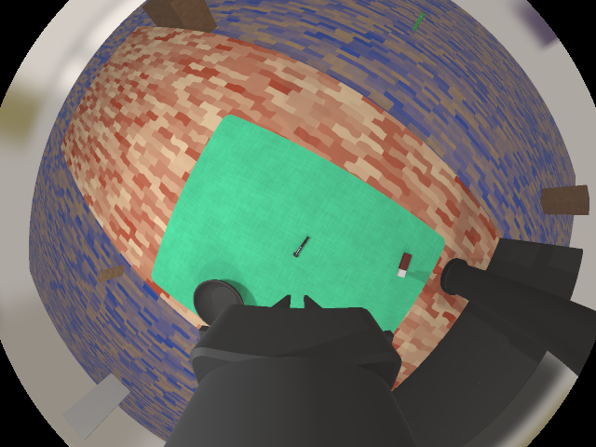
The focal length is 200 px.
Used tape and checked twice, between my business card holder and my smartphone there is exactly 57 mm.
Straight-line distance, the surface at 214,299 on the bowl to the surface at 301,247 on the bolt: 218 mm.
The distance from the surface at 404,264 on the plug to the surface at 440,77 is 1848 mm.
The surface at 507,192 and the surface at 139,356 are 3923 mm apart.
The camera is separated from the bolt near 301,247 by 366 mm.
